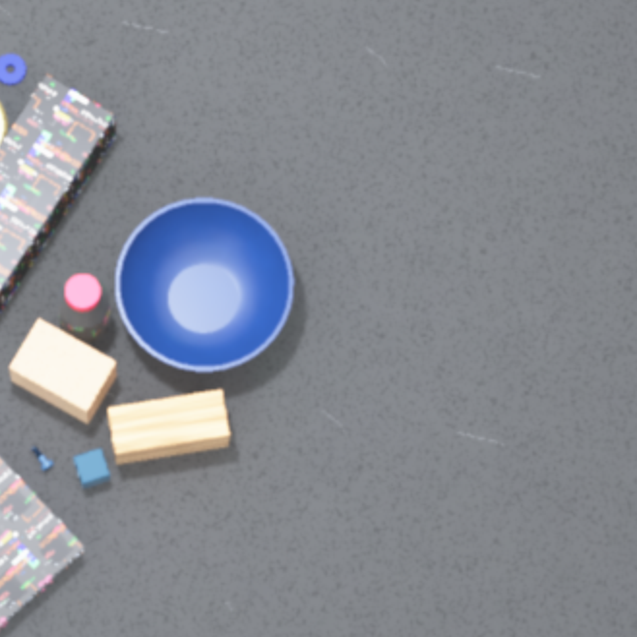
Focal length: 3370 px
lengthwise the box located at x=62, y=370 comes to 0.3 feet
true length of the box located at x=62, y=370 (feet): 0.3
